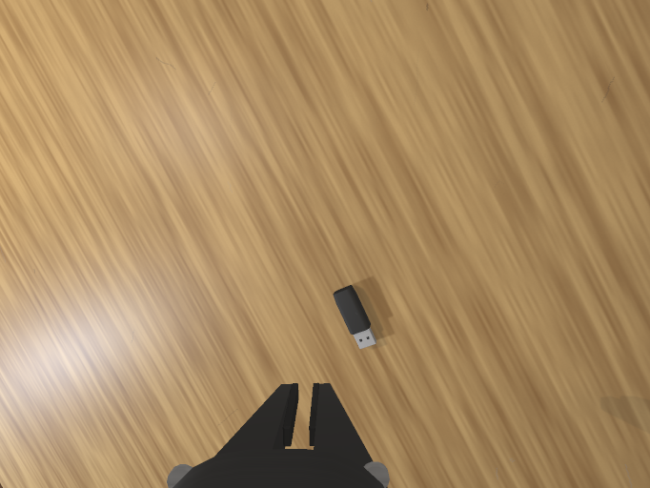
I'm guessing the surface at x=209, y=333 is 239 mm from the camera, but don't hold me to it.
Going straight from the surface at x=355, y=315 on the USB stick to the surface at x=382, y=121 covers 125 mm.
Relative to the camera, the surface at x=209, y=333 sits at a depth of 284 mm.
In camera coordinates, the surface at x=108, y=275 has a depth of 299 mm.
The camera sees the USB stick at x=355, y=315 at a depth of 239 mm.
